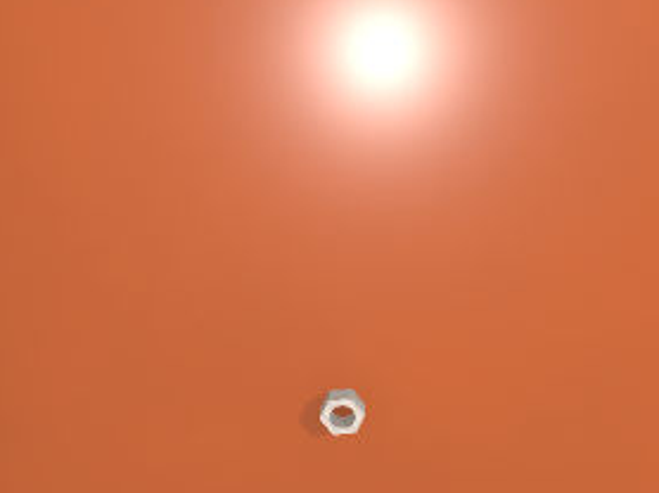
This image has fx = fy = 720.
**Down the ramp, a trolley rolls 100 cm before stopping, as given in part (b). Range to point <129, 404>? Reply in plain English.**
18.6 cm, roughly.

